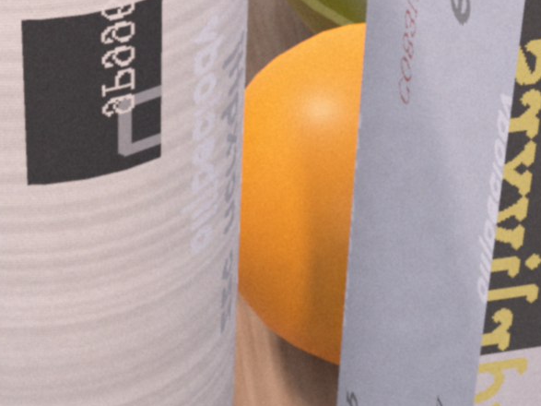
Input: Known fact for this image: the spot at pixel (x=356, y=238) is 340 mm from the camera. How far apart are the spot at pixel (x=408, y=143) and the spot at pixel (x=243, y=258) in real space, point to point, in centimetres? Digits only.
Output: 9.1
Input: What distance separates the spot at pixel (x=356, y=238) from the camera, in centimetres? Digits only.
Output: 34
